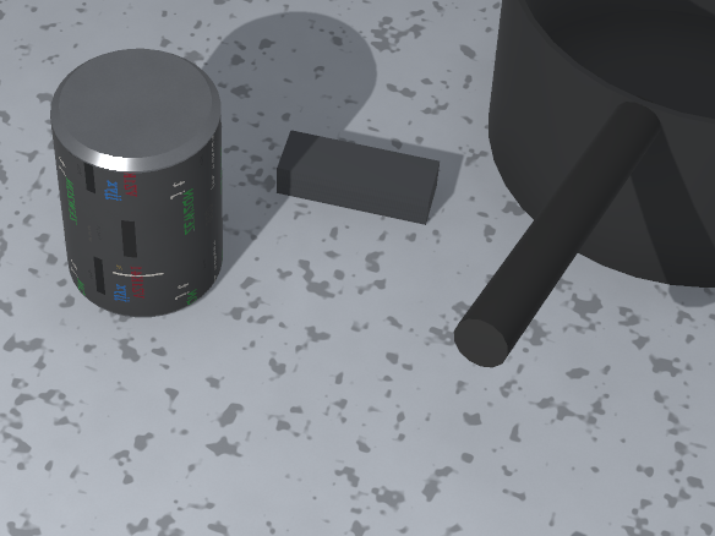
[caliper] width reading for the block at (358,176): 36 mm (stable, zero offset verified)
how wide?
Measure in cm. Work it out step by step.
Physical size: about 3.6 cm (your figure)
Answer: 3.6 cm
